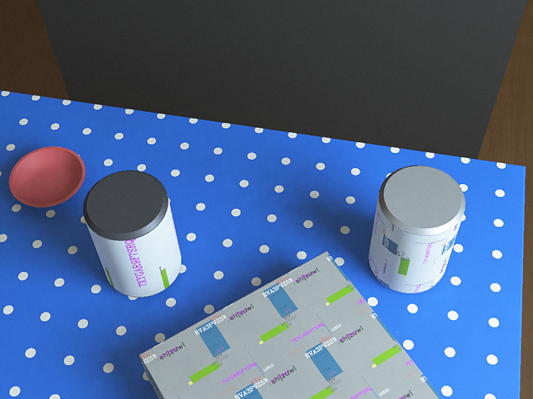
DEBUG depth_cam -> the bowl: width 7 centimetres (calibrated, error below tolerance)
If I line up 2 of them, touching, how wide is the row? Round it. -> 14 centimetres
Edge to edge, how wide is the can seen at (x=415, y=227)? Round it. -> about 6 centimetres
